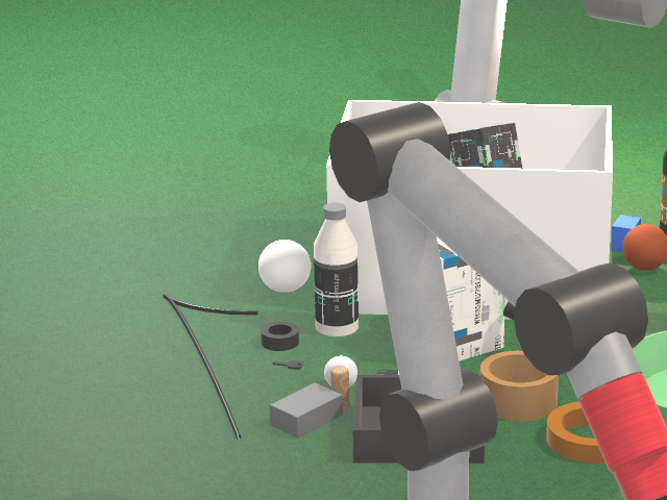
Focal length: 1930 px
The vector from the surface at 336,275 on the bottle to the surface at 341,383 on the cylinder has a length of 22 cm.
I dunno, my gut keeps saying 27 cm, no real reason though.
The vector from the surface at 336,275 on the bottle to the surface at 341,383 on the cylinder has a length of 22 cm.
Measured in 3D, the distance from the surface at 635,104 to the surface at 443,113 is 73 cm.
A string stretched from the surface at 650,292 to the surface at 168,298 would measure 68 cm.
